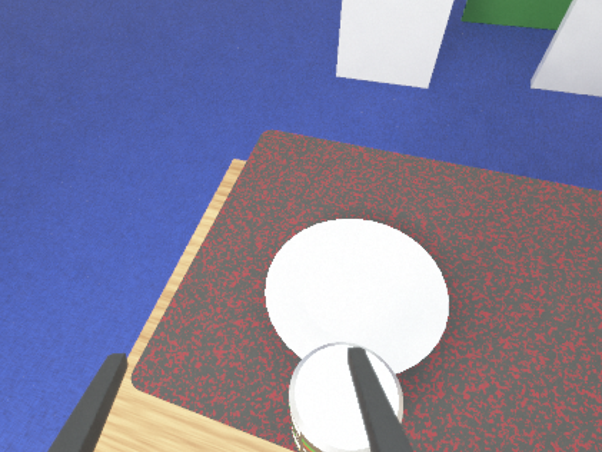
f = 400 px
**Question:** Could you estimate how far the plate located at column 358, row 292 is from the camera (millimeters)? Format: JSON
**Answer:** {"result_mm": 421}

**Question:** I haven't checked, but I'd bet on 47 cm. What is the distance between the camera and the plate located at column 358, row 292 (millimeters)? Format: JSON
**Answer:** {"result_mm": 421}

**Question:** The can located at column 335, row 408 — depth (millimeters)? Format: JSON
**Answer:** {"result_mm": 252}

